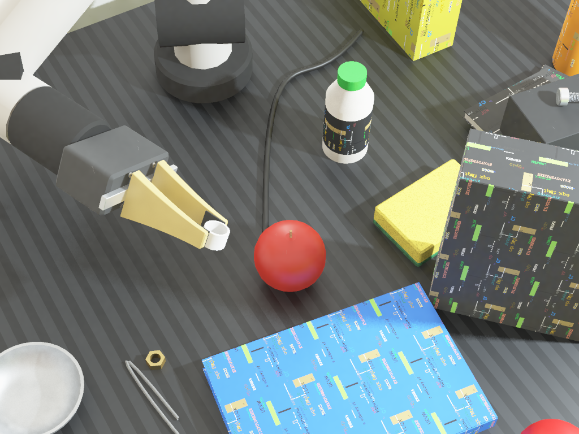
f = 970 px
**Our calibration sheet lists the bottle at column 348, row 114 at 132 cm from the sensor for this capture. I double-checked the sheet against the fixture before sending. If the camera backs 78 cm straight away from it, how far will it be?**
210 cm

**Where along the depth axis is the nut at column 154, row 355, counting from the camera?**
approx. 121 cm

